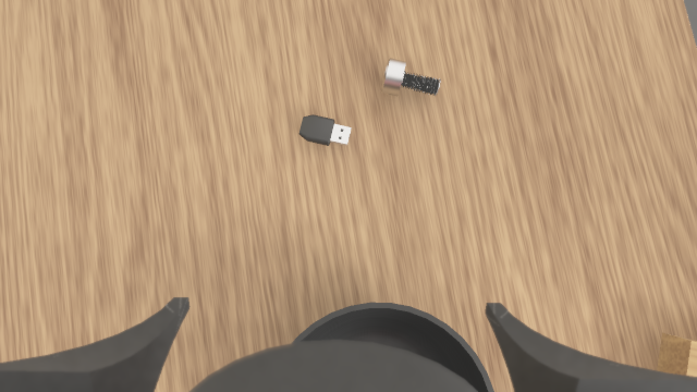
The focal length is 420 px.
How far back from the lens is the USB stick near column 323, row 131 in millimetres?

Around 280 millimeters.

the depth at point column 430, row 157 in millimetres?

Around 286 millimeters.

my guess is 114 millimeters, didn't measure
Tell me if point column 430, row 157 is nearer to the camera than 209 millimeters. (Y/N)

N.

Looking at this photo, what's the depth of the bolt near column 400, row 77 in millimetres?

Around 269 millimeters.

